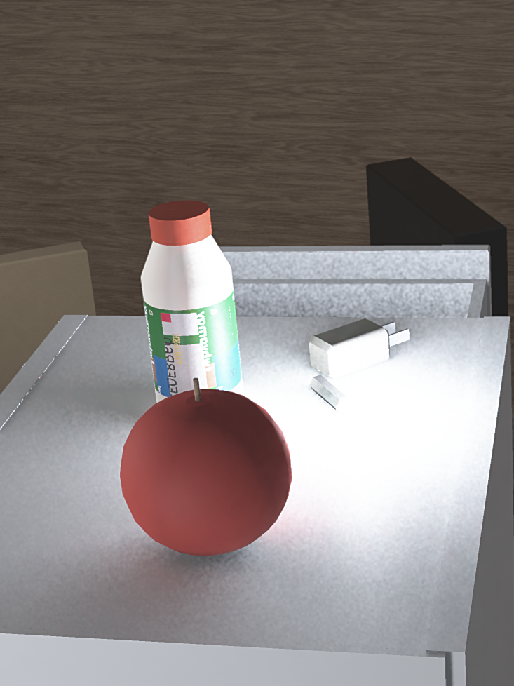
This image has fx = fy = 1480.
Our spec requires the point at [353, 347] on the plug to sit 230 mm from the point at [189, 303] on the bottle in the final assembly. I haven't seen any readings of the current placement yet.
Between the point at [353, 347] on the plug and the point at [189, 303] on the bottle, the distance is 106 mm.
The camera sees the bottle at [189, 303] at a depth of 727 mm.
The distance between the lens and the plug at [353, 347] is 787 mm.
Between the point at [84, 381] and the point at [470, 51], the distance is 2984 mm.
